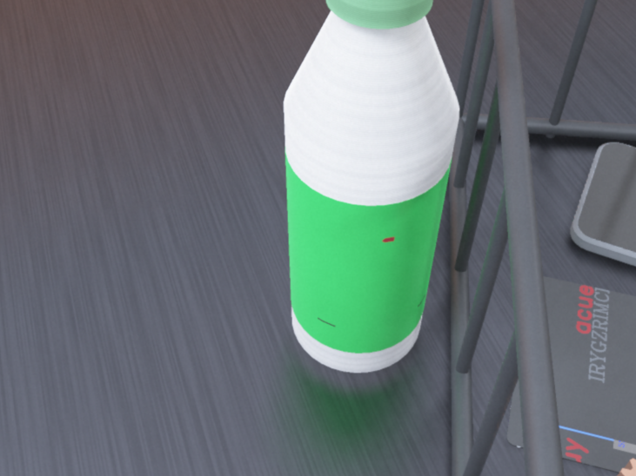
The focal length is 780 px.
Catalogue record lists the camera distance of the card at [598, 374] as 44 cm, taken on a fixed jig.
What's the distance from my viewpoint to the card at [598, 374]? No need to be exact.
44 cm.
